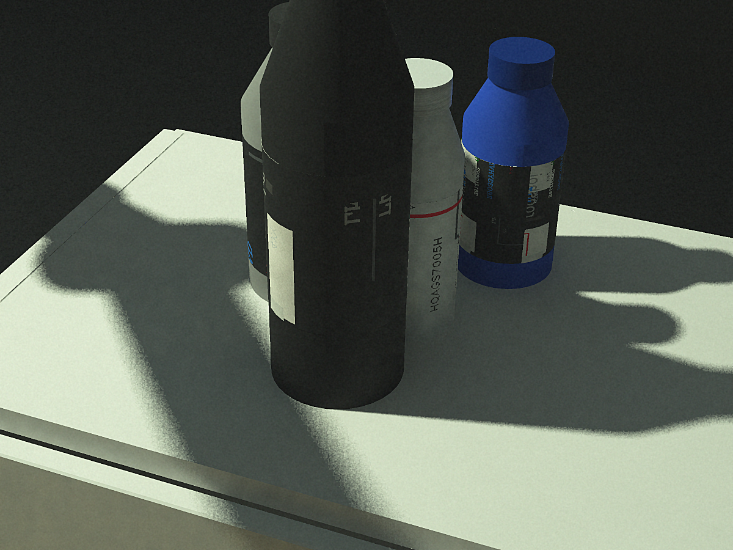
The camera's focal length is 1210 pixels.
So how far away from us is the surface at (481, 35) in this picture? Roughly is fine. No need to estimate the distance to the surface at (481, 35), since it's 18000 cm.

18000 cm can't be right. It looks like about 363 cm.

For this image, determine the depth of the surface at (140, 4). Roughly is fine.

approx. 381 cm

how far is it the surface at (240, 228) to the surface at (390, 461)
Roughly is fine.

approx. 19 cm

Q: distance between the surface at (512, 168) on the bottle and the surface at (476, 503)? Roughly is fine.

approx. 16 cm

